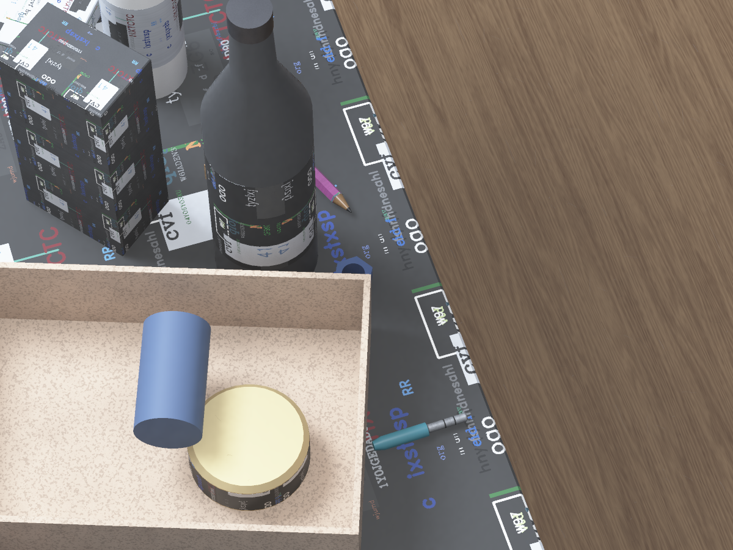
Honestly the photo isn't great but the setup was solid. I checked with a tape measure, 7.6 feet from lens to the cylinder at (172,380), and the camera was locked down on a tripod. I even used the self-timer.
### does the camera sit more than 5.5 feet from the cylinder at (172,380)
Yes

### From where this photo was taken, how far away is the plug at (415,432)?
7.8 feet

